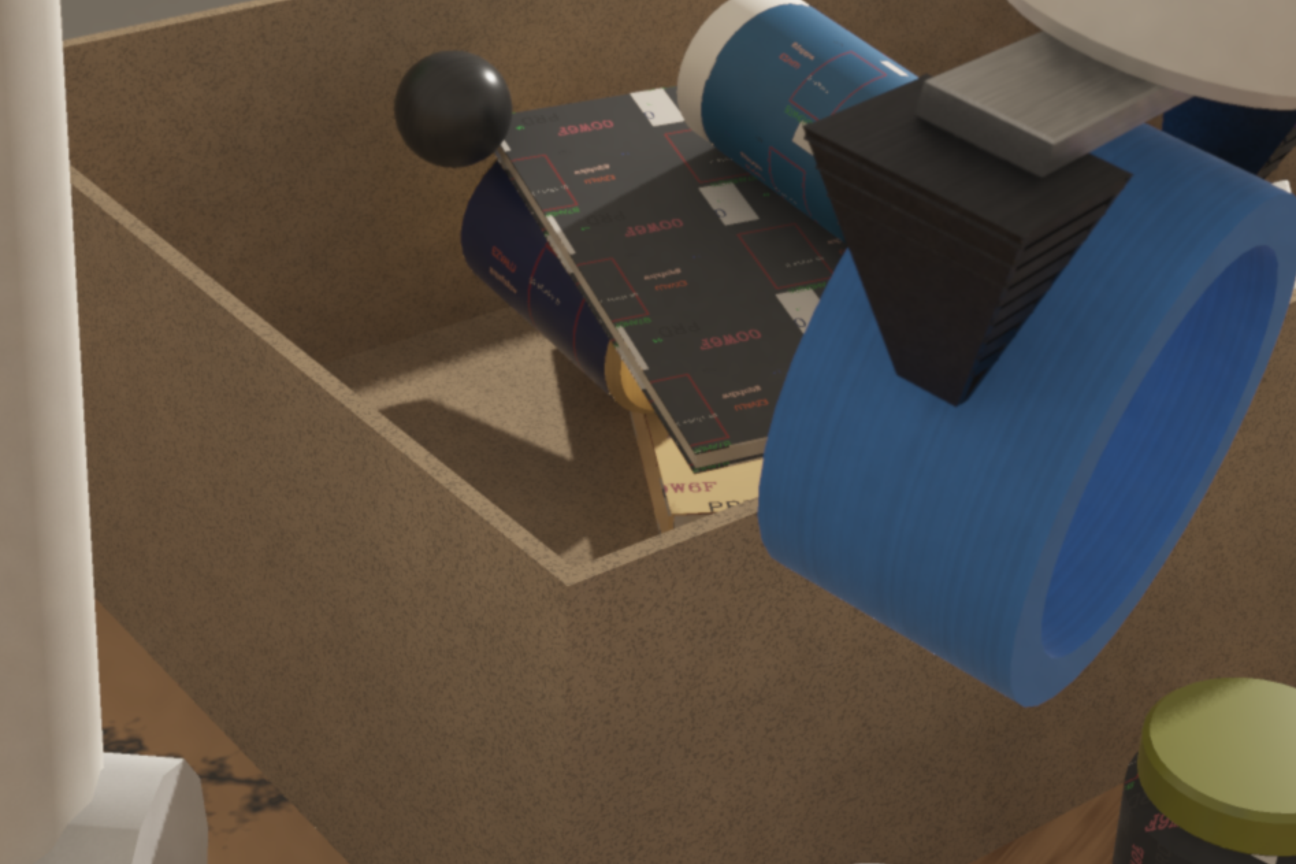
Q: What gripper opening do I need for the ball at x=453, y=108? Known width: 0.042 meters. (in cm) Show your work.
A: True size = 4.2 cm, as given
So the width is 4.2 cm.
